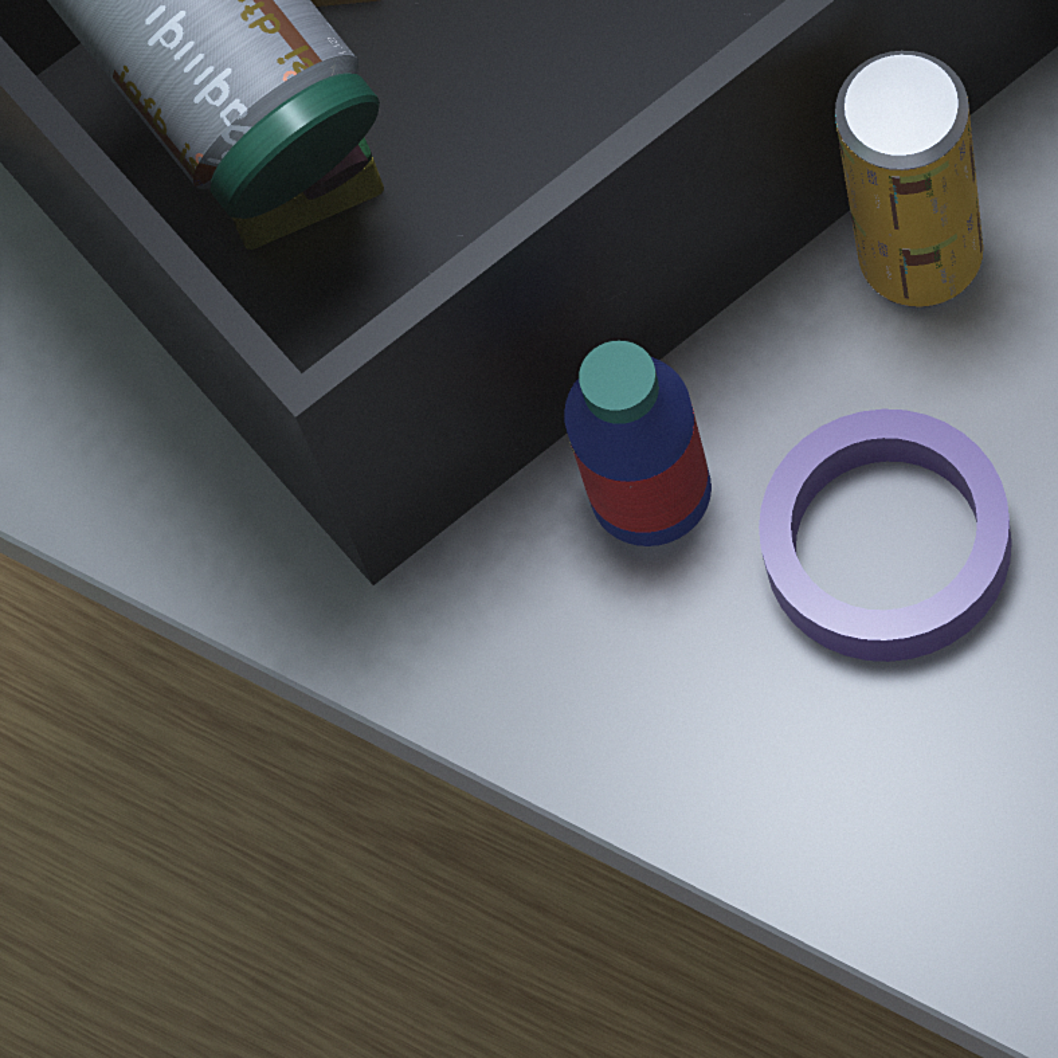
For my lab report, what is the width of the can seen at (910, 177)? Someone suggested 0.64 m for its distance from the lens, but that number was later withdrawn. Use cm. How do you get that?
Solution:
Distance ~ 177.2 cm
Edges: (848, 187), (975, 169)
Size in the image = sqrt((975 - 848)**2 + (187 - 169)**2) = 128 px
Focal length ~ 4420 px
Actual size = distance * size in the image / focal length = 177.2 * 128 / 4420 = 5.1 cm
